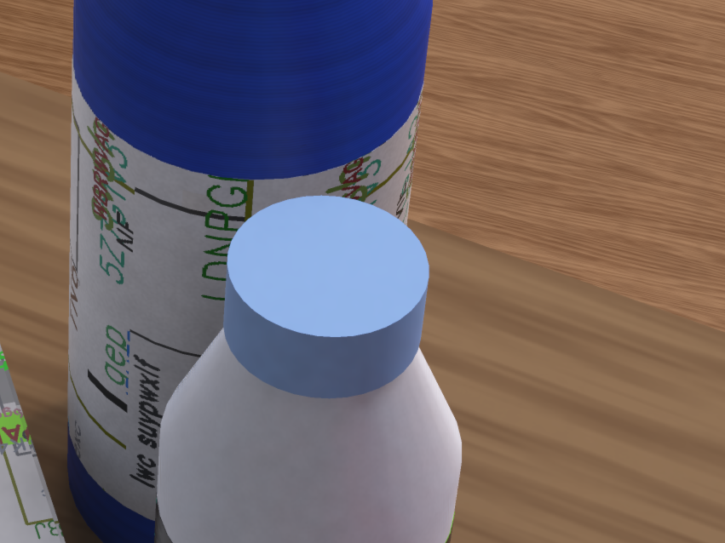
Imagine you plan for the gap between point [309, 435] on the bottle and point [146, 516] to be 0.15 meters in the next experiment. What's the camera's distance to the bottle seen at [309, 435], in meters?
Approximately 0.452 meters
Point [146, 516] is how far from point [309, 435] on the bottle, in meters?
Approximately 0.113 meters
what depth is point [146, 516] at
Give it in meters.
Approximately 0.559 meters
